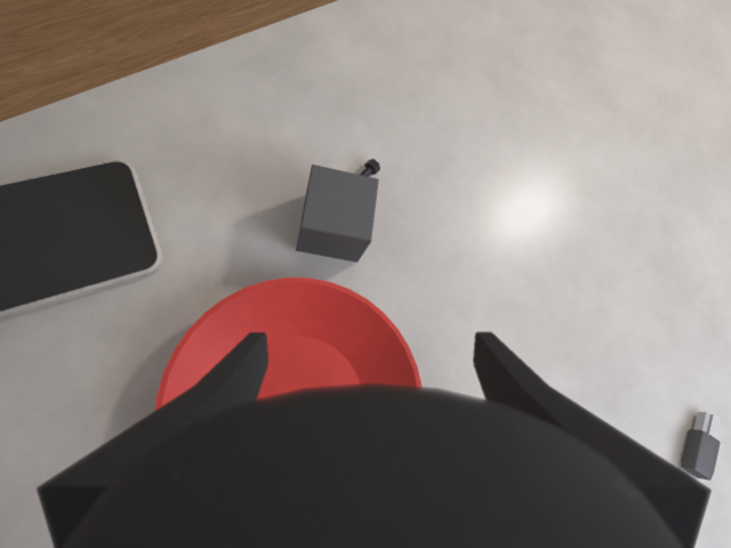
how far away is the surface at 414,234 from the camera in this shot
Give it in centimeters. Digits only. 30.2
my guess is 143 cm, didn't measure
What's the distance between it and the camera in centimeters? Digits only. 30.2
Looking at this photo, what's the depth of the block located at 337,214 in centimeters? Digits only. 24.8
